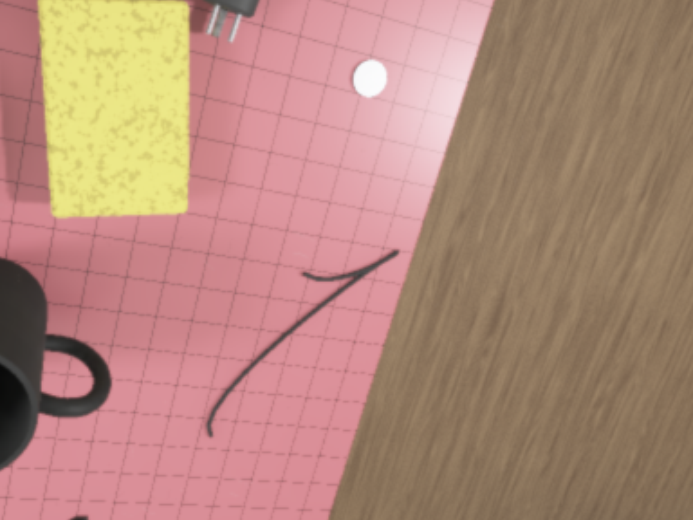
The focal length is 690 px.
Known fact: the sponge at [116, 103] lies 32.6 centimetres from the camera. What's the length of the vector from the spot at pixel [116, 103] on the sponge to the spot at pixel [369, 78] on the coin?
14.4 centimetres

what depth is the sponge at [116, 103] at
32.6 centimetres

